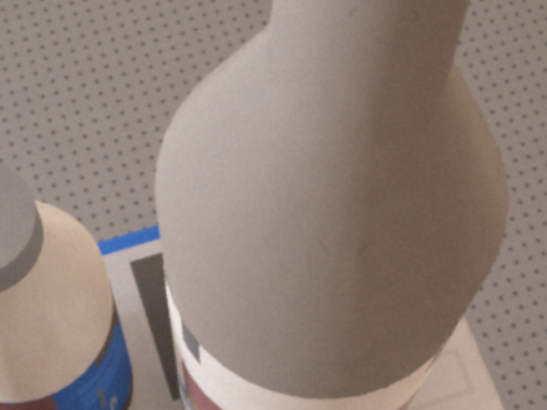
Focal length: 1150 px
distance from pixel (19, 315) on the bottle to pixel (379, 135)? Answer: 127 millimetres
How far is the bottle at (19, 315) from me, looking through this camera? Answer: 283 millimetres
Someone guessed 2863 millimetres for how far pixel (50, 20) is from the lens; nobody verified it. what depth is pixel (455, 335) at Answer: 430 millimetres
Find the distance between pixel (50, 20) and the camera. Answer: 1560 millimetres
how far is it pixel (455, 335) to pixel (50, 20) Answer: 1226 millimetres
